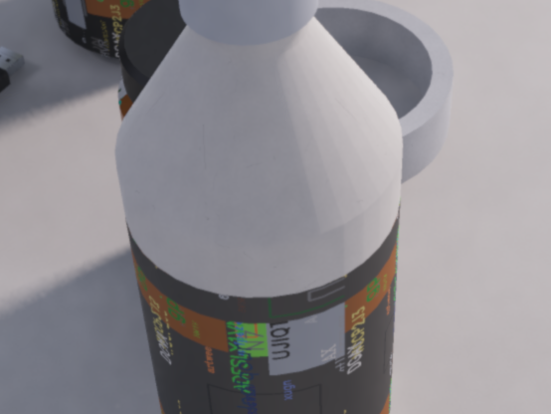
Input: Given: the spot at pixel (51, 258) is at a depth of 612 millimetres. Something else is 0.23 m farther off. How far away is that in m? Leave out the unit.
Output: 0.842
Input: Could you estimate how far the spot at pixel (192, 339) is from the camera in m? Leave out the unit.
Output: 0.425
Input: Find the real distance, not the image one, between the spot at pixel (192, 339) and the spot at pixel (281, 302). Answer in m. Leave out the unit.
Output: 0.042
